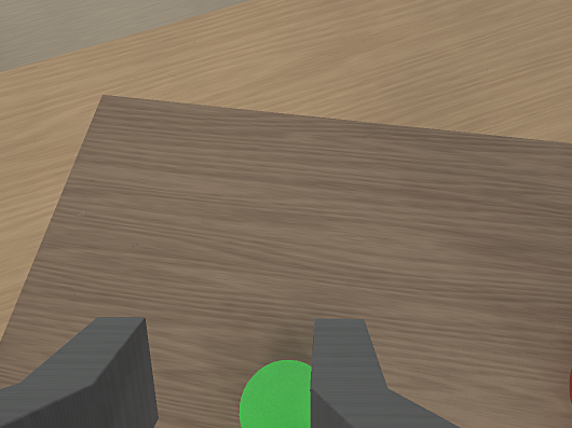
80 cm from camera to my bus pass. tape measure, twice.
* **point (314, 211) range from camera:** 25 cm
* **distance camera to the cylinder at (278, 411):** 18.9 cm
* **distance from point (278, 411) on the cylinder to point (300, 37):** 22.6 cm
